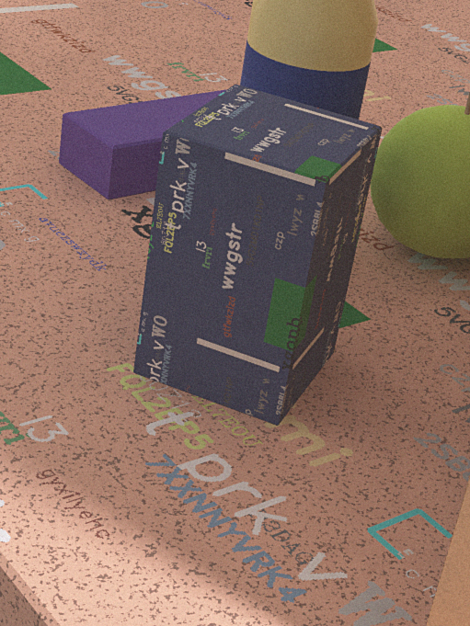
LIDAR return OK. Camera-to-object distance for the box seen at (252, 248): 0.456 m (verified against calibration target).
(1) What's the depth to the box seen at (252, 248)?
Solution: 0.456 m
